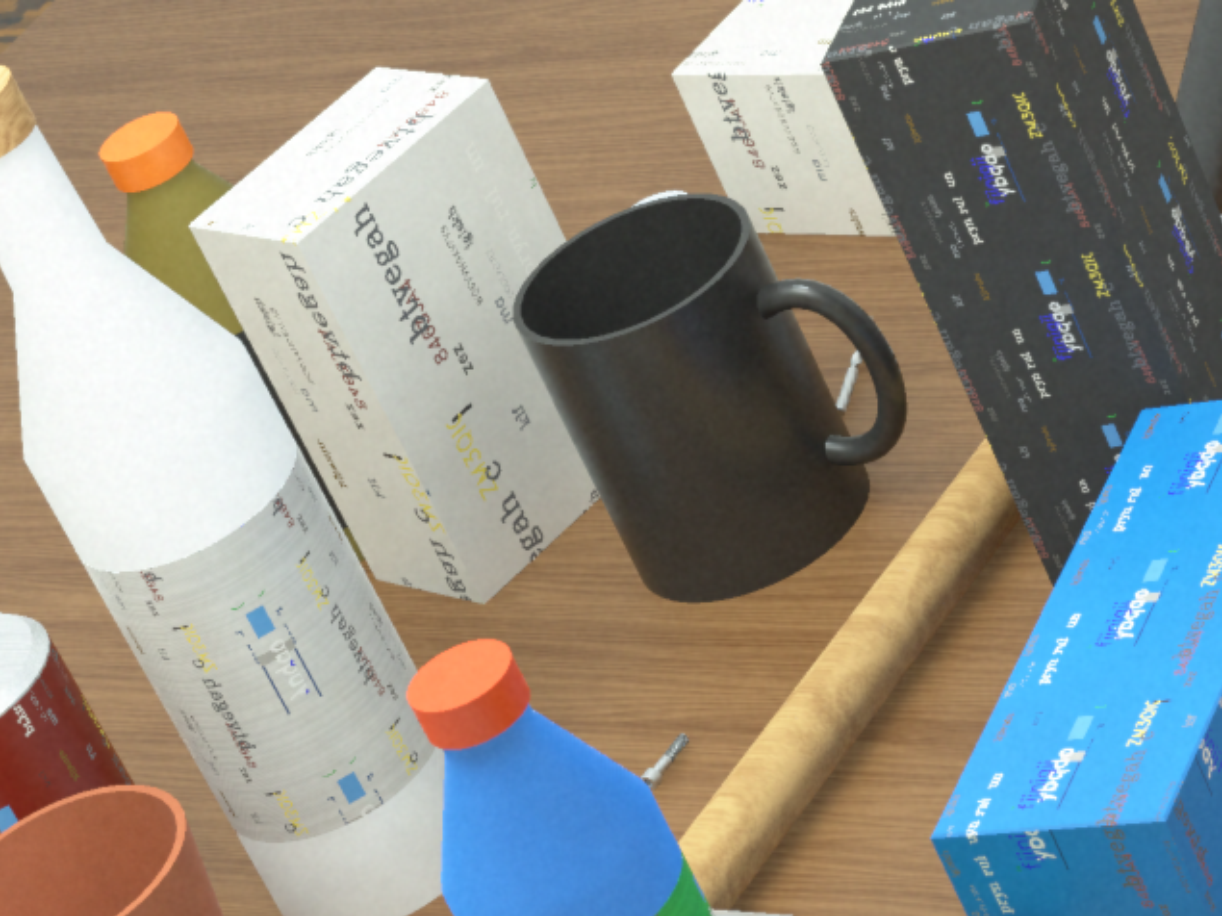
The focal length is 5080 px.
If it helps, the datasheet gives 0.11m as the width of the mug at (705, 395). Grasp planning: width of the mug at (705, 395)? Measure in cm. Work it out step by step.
Real size: about 11.0 cm (from the question)
So the width is 11.0 cm.
